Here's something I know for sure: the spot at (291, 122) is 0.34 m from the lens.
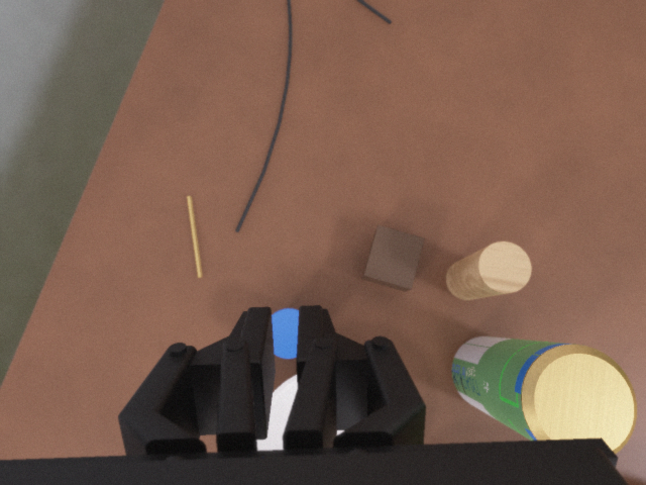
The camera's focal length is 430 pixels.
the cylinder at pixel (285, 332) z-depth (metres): 0.27
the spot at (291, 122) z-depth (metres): 0.34
